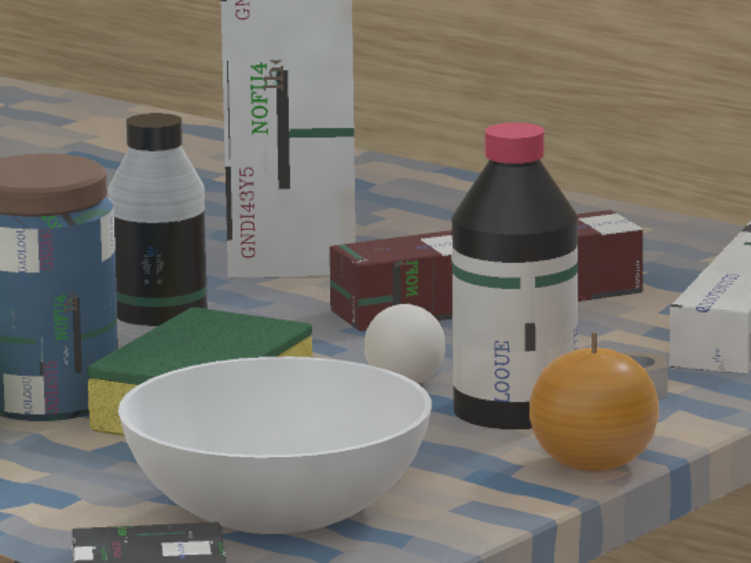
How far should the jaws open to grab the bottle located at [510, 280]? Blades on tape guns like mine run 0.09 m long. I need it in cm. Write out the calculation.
Depth ≈ 221.2 cm
Edge pixels: (453, 275), (577, 275)
Span in the image = 577 − 453 = 124 px
Focal length ≈ 4360 px
Physical span = depth × span in the image / focal length = 221.2 × 124 / 4360 = 6.3 cm
